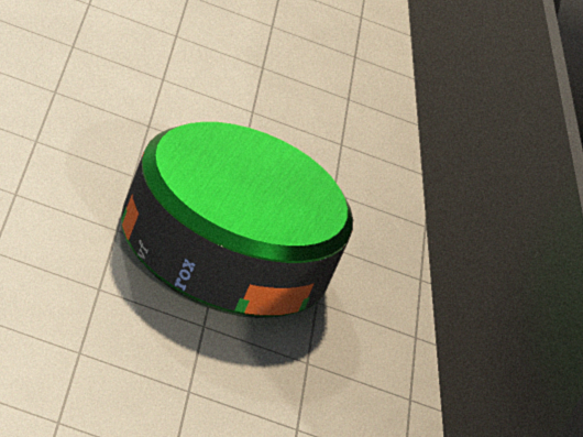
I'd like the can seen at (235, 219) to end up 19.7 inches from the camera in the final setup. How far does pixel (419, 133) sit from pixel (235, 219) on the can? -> 7.6 inches
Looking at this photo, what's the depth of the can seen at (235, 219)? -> 33 inches
